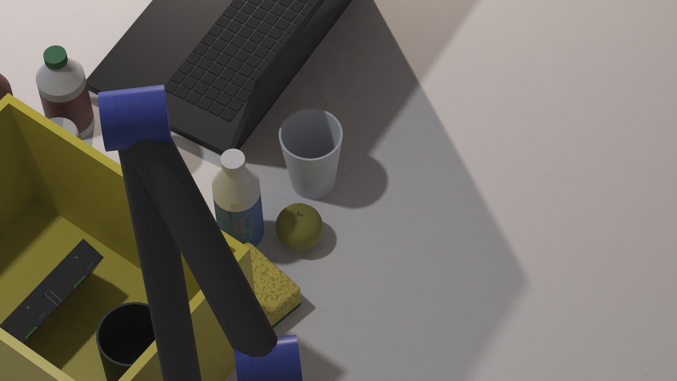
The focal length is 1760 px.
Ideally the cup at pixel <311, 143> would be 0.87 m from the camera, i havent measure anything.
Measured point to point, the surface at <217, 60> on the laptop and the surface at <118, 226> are 0.34 m apart.
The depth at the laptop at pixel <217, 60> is 2.45 m.
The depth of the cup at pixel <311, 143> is 2.33 m.
